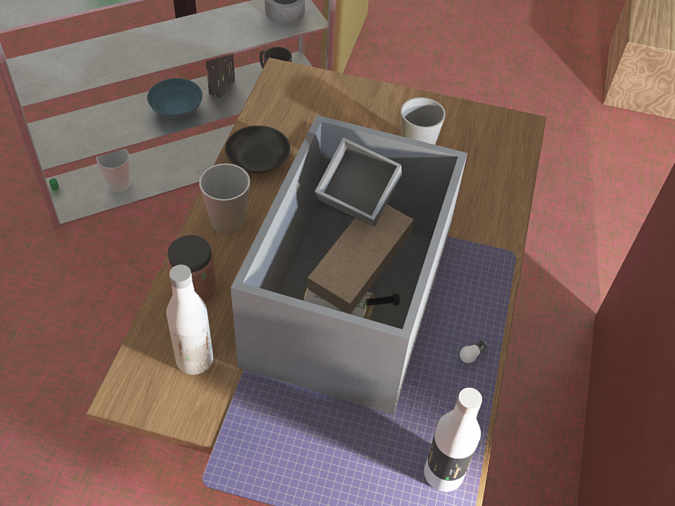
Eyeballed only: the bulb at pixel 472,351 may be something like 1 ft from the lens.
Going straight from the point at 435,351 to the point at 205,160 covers 4 ft.
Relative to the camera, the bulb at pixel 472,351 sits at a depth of 4 ft.
